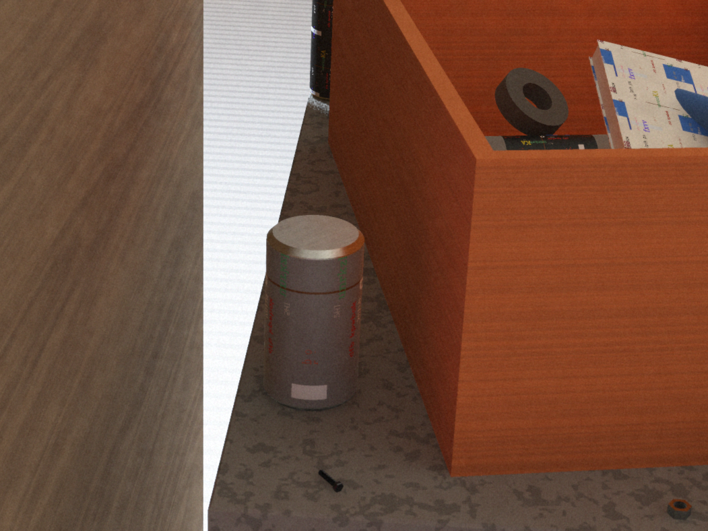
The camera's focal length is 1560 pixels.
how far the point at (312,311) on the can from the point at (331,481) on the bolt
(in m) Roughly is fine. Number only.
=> 0.12
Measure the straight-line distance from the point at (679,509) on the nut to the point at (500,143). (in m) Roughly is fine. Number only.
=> 0.5
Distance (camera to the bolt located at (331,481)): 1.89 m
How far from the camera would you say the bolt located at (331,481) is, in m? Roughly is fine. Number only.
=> 1.89
